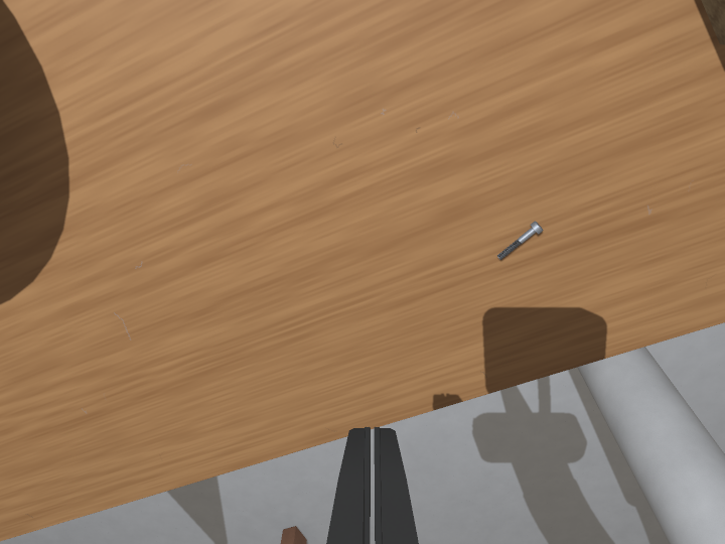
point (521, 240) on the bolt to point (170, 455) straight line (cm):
24
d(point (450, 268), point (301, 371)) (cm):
10
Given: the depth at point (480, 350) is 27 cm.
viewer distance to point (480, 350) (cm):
27
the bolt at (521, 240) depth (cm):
23
